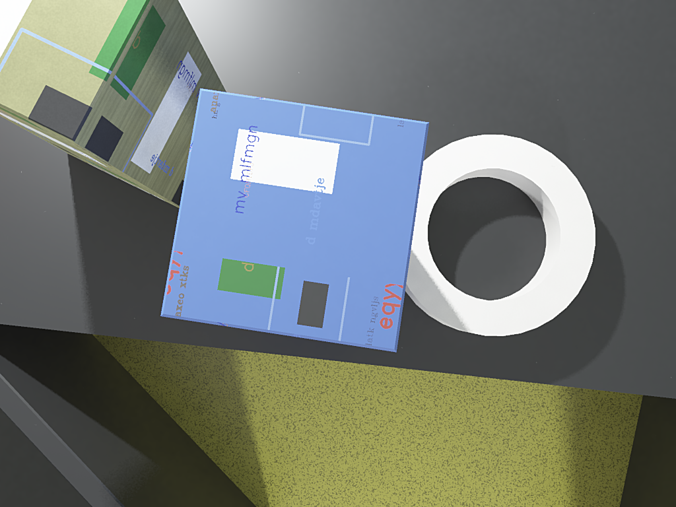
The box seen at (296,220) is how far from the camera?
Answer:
17.6 centimetres
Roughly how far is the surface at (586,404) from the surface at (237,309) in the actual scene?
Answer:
45.6 centimetres
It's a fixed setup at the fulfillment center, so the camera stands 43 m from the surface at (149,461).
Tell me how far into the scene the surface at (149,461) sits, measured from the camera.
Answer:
43 m can't be right. It looks like about 43.3 centimetres.
